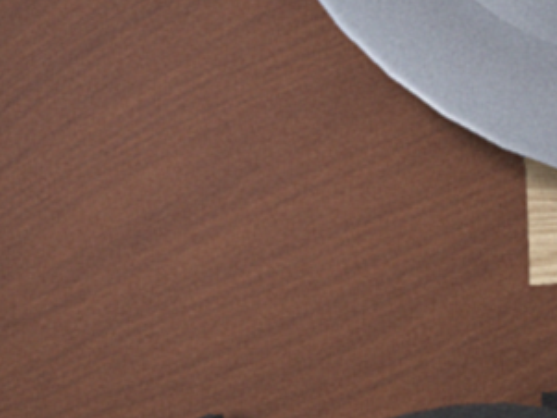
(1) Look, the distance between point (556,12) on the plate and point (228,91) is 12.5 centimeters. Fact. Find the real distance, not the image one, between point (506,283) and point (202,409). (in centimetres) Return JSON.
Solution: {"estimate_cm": 12}
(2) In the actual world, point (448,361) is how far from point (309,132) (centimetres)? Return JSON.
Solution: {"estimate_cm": 9.4}
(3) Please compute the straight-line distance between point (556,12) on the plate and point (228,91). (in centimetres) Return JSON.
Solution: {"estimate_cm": 12.5}
